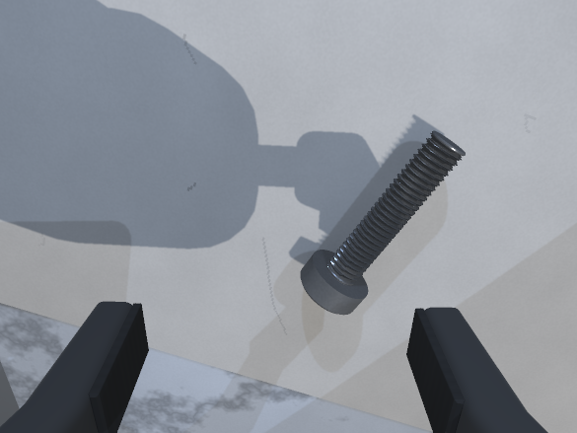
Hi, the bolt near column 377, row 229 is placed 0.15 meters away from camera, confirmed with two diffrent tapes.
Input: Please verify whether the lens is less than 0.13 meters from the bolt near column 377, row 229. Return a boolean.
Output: false
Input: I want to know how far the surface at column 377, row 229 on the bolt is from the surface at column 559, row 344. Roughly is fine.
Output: 0.11 meters
